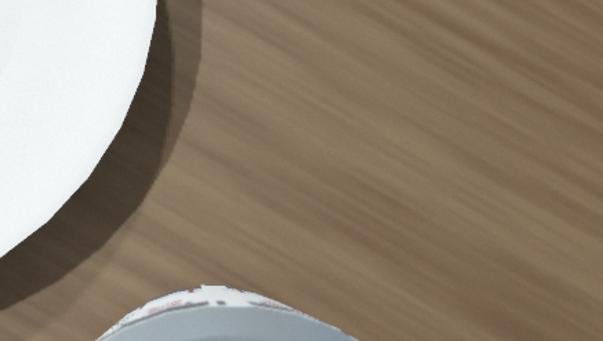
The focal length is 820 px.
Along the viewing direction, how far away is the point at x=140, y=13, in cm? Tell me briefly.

The camera is separated from the point at x=140, y=13 by 21 centimeters.

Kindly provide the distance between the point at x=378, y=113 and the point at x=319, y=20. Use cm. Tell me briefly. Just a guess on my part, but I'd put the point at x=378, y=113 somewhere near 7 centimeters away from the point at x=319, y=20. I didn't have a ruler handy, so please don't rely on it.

As the crow flies, the point at x=378, y=113 to the point at x=319, y=20 is 3 centimeters.

